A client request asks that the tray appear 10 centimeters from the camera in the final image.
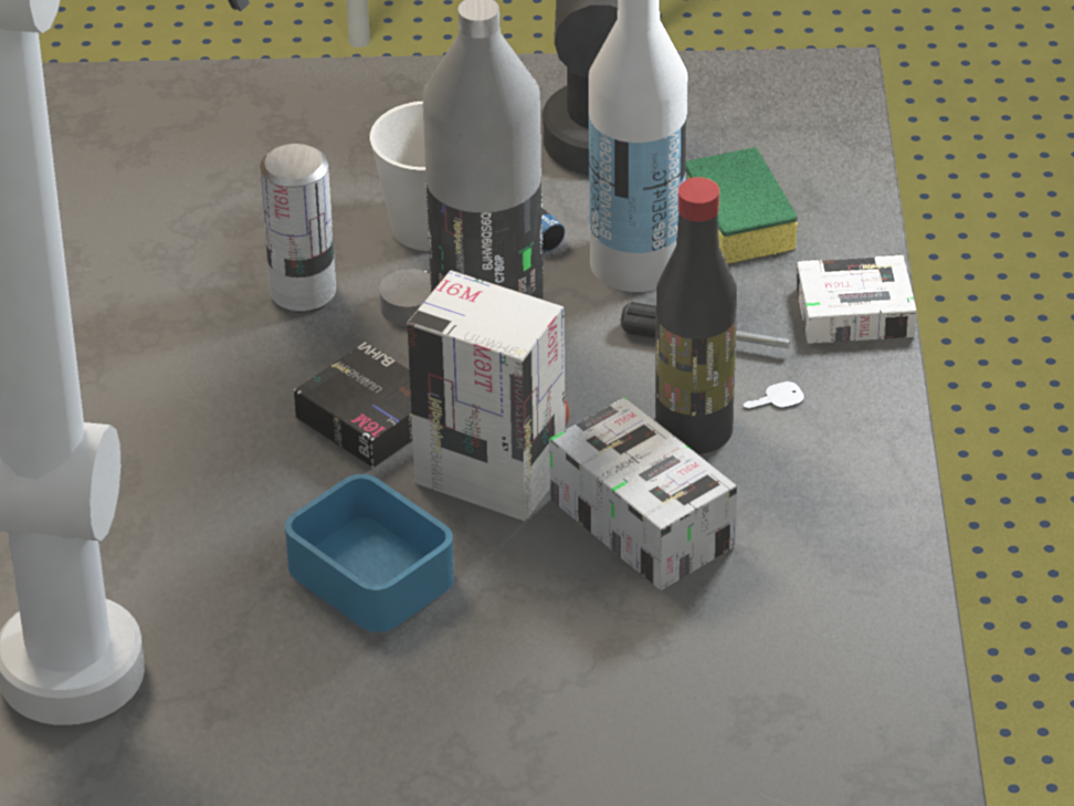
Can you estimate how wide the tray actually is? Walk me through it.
Depth ≈ 264.0 cm
Endpoints: (305, 505), (435, 598)
Apparent span = √((435 − 305)² + (598 − 505)²) = 160 px
Focal length ≈ 3620 px
Real span = depth × apparent span / focal length = 264.0 × 160 / 3620 = 11.7 cm
